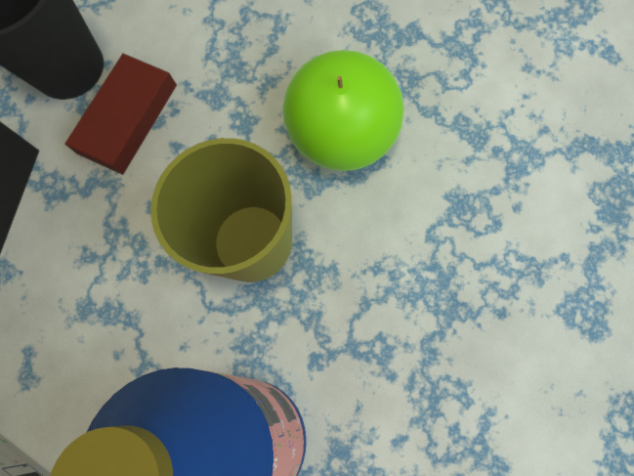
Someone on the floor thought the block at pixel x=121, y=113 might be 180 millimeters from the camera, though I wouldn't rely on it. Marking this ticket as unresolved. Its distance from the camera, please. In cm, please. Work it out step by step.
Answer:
True span: about 3.9 cm
Opposite edges: (95, 96), (149, 129)
Span in the image = sqrt((149 - 95)^2 + (129 - 96)^2) = 63 px
Focal length: about 680 px
Depth = focal length * true span / span in the image = 680 * 3.9 / 63 = 42.1 cm
